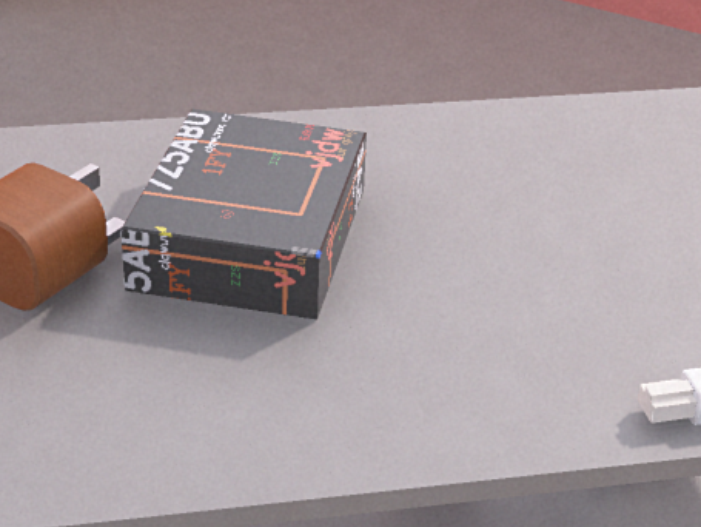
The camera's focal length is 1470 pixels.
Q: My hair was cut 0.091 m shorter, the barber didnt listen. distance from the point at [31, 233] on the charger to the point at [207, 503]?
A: 0.116 m
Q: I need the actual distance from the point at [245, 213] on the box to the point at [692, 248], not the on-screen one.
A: 0.171 m
